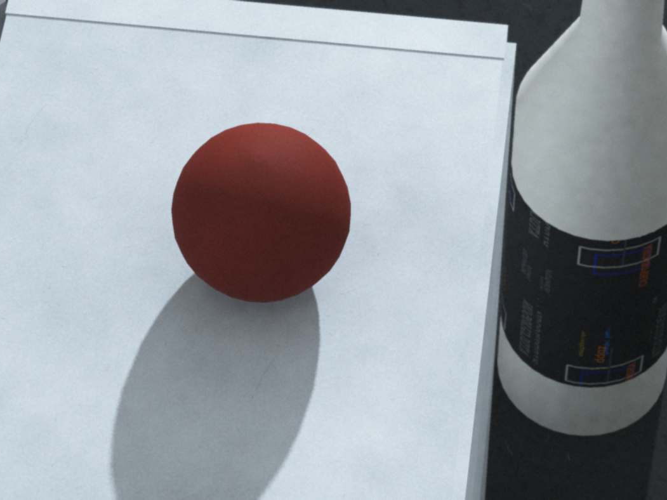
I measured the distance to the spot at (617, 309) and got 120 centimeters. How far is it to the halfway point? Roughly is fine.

60 centimeters

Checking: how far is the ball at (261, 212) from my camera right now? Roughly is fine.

88 centimeters

